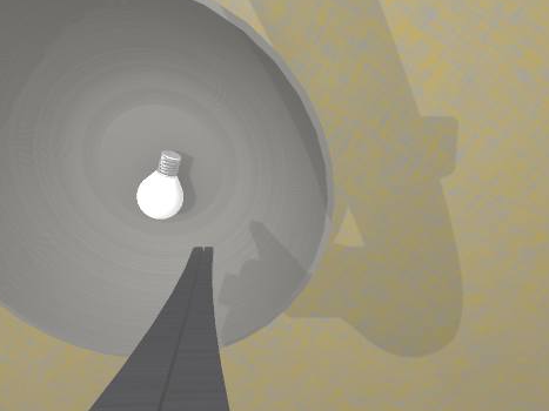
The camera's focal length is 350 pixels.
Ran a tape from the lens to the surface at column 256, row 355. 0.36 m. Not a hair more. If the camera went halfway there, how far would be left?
It works out to 0.18 m.

